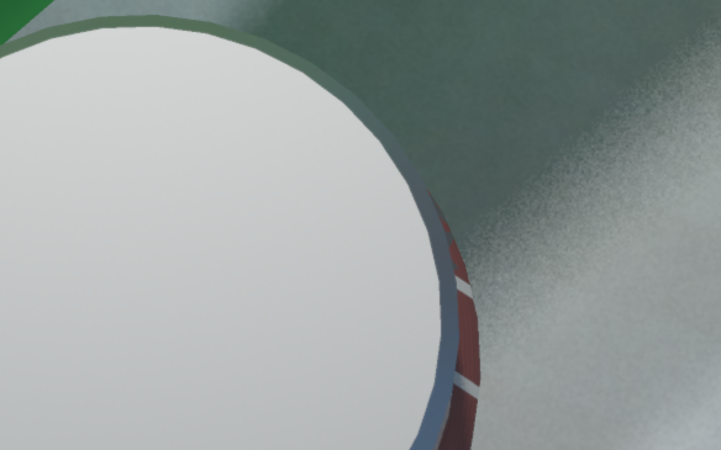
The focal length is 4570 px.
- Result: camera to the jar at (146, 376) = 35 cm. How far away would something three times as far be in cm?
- That would be 105 cm.
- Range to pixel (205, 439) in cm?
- 34.9 cm from the camera.
